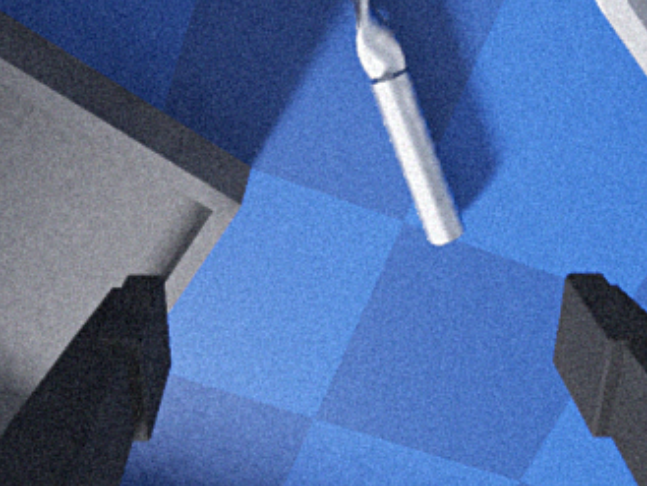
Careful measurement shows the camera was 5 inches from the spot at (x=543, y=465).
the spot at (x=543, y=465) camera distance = 5 inches
